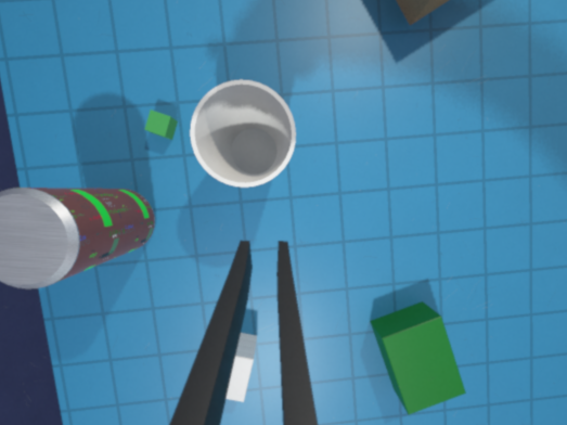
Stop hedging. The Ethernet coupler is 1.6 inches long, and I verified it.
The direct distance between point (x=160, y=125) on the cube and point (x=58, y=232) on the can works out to 5.4 inches.
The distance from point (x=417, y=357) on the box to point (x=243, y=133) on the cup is 11.4 inches.
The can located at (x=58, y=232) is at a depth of 7.2 inches.
